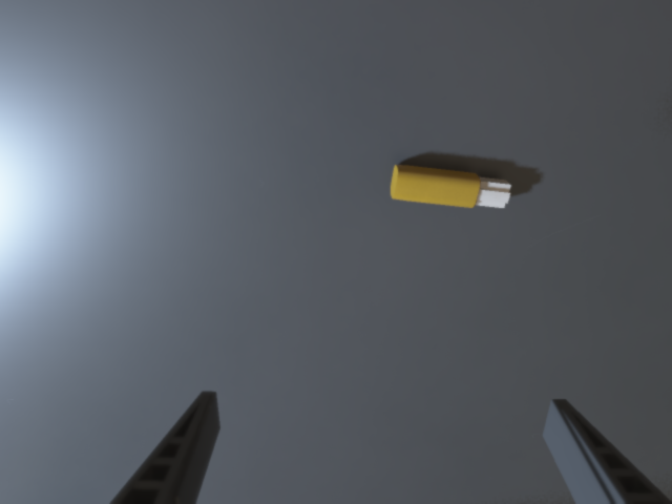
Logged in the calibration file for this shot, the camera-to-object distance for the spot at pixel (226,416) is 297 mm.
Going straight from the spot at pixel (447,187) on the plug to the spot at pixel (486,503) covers 245 mm.
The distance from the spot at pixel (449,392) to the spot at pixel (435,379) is 14 mm.
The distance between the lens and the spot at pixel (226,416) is 297 mm.
